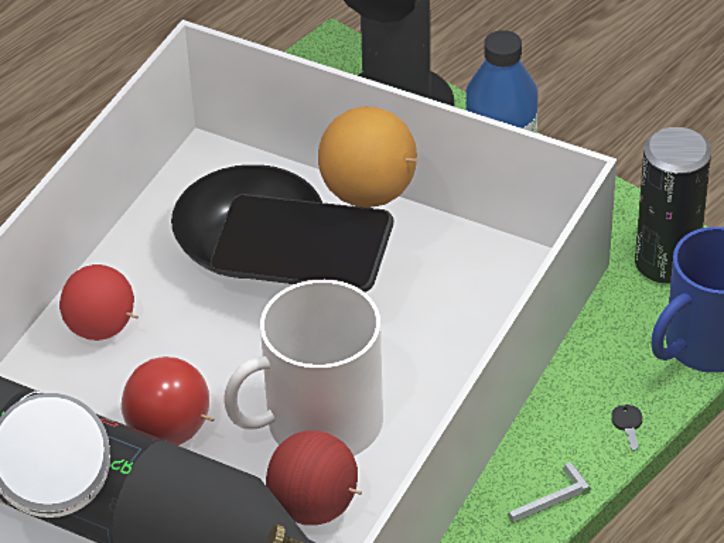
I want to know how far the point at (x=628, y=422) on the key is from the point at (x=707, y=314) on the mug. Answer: The Euclidean distance from the point at (x=628, y=422) on the key to the point at (x=707, y=314) on the mug measures 0.1 m.
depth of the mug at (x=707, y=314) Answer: The mug at (x=707, y=314) is at a depth of 1.79 m.
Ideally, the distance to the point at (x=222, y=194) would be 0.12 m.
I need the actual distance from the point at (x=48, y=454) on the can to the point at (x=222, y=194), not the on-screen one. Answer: A straight line from the point at (x=48, y=454) on the can to the point at (x=222, y=194) would be 0.4 m long.
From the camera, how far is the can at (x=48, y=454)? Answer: The depth at the can at (x=48, y=454) is 1.64 m.
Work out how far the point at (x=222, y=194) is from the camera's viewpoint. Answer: The range from the camera to the point at (x=222, y=194) is 1.96 m.
